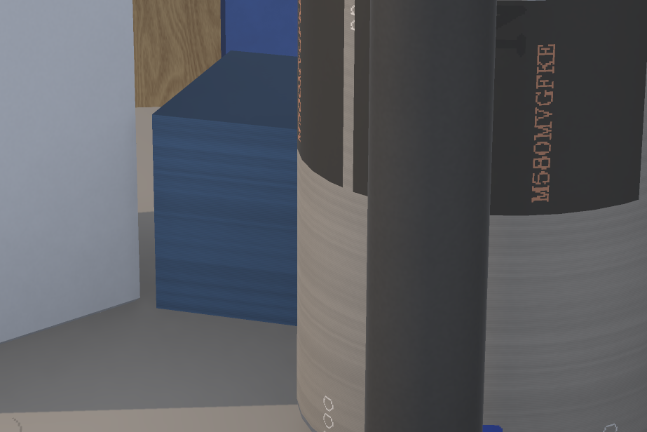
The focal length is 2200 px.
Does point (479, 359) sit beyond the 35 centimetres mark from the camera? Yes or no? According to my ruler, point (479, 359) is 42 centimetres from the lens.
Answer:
yes
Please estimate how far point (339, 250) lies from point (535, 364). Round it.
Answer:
approx. 5 centimetres
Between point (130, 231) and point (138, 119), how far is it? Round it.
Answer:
approx. 15 centimetres
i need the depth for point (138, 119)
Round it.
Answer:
approx. 71 centimetres
